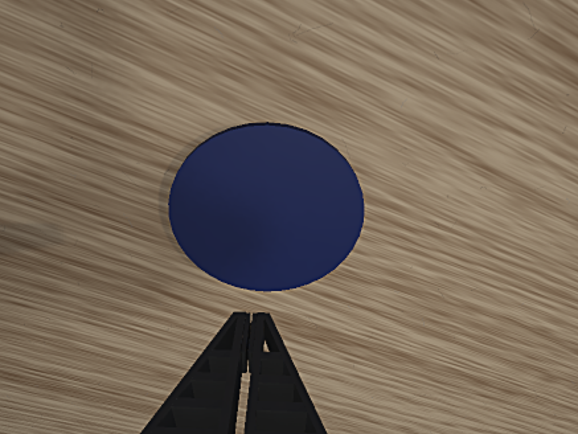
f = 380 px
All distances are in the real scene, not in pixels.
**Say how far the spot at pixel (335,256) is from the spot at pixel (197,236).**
70 millimeters

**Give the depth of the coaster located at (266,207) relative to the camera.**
178 millimeters

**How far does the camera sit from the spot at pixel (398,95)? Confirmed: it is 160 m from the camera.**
Roughly 156 millimeters. The 160 m figure must have the wrong number or unit.

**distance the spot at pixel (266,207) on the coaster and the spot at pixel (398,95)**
74 millimeters

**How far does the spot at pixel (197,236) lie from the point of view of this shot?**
186 millimeters

